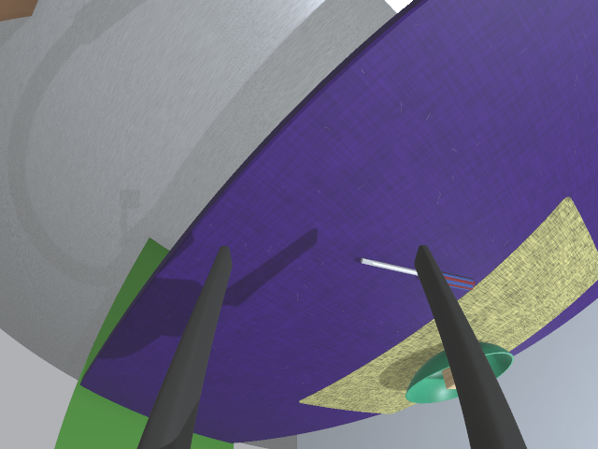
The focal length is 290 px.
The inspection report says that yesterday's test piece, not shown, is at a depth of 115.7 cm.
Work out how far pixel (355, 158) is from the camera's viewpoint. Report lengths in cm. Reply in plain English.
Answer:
Roughly 20 cm.
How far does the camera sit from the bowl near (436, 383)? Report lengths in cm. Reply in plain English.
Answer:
It's about 41.2 cm away.
